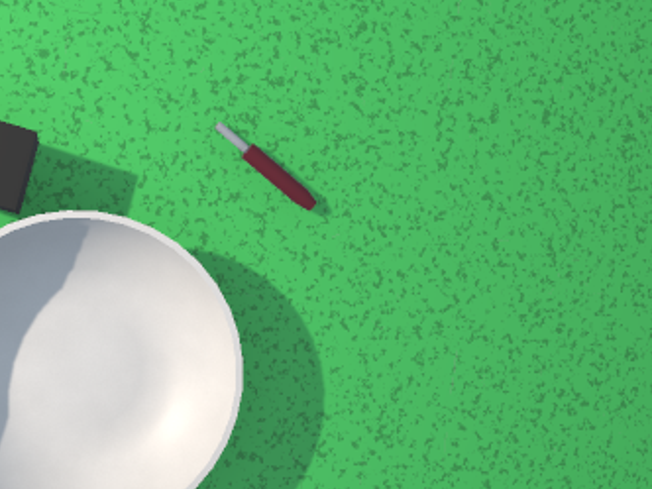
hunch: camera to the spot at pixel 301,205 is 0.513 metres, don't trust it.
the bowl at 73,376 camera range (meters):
0.365
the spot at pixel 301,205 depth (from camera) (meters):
0.397
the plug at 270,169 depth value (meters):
0.39
